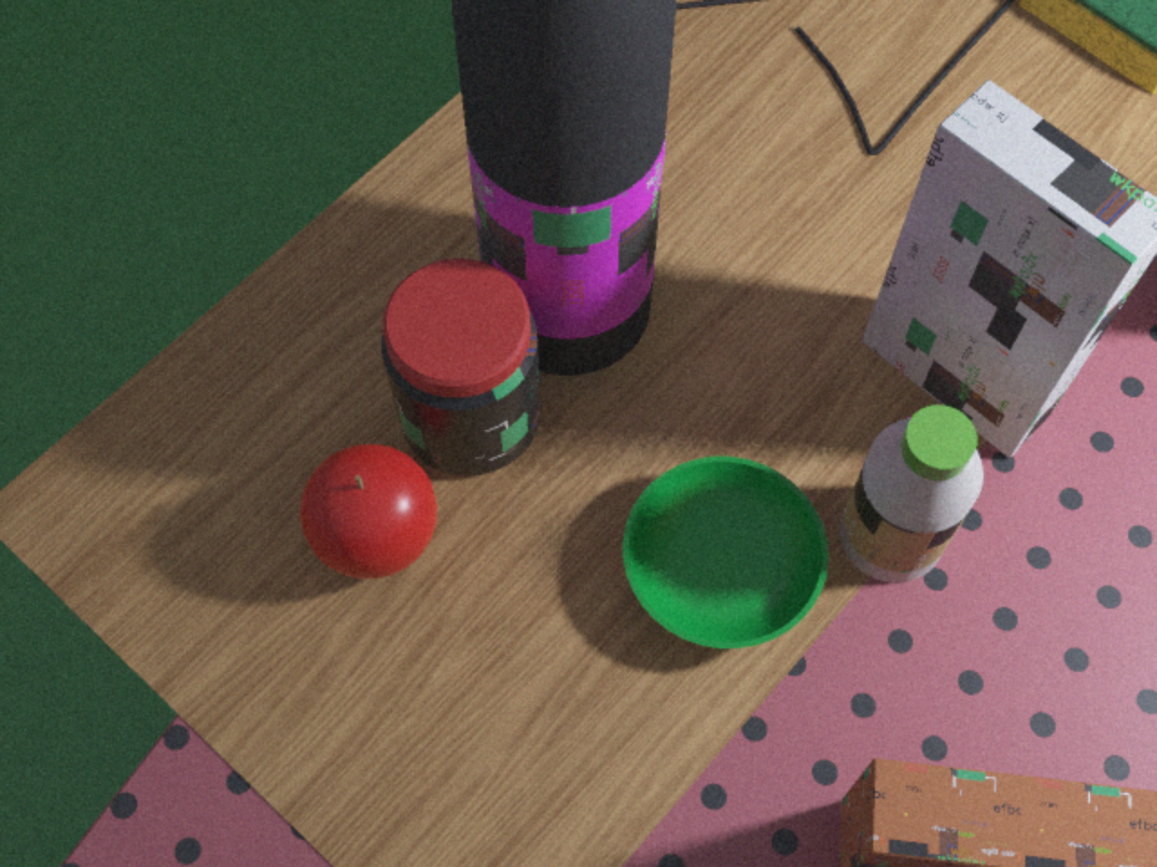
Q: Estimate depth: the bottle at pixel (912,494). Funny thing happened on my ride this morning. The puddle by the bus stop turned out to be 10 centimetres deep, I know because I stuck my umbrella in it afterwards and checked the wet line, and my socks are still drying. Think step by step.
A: Real span ≈ 4.9 cm
Endpoints: (862, 468), (963, 518)
Span in pixels = sqrt((963 - 862)^2 + (518 - 468)^2) = 113 px
Focal length ≈ 1480 px
Distance from the camera = focal length * real span / span in pixels = 1480 * 4.9 / 113 = 64.2 cm
